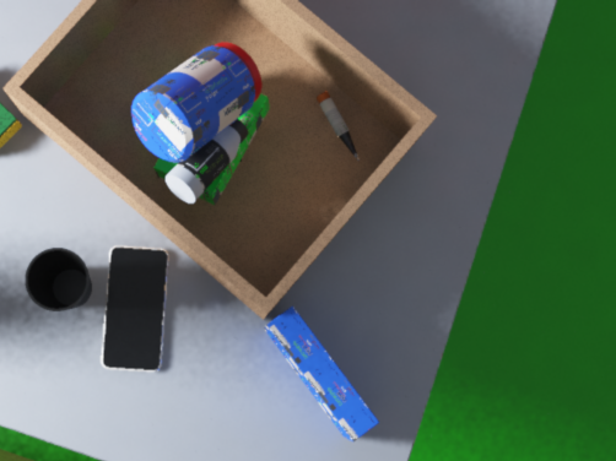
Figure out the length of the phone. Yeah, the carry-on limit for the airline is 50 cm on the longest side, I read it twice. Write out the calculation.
Depth: about 124.1 cm
Opposite edges: (130, 369), (139, 247)
Apparent size = sqrt((139 - 130)^2 + (369 - 247)^2) = 122 px
Focal length: about 1000 px
Actual size = depth * apparent size / focal length = 124.1 * 122 / 1000 = 15.1 cm
